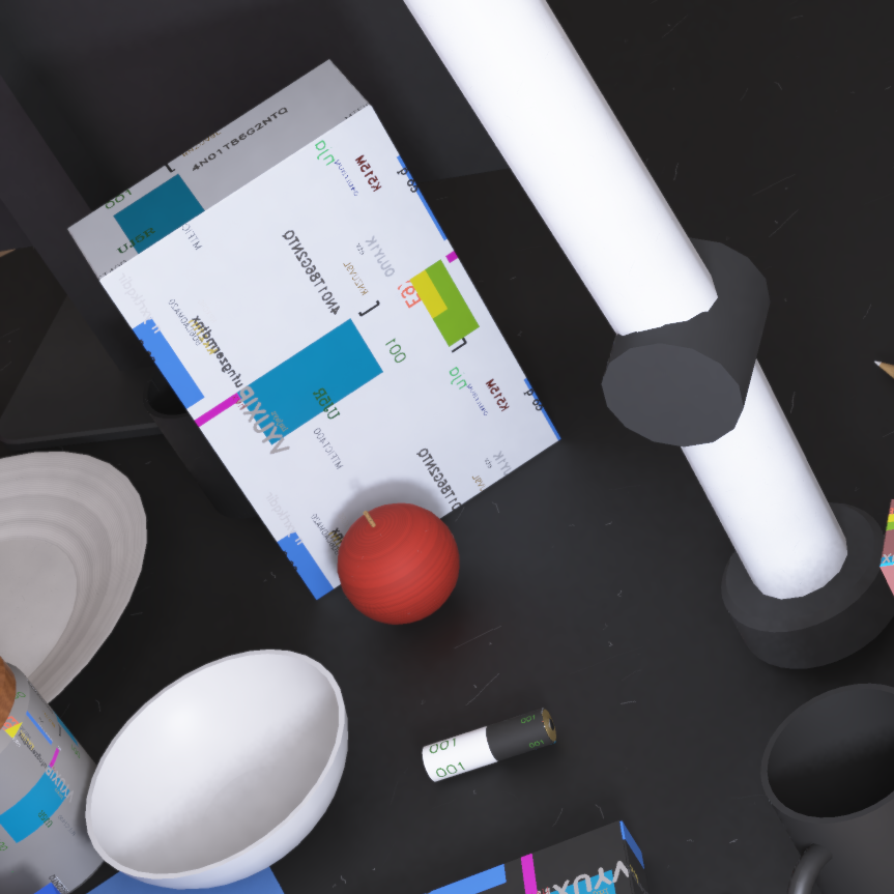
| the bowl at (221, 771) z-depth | 1.48 m. |
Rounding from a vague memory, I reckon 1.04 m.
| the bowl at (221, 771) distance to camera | 1.48 m. |
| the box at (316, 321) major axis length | 0.25 m. |
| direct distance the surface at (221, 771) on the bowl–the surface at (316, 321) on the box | 0.24 m. |
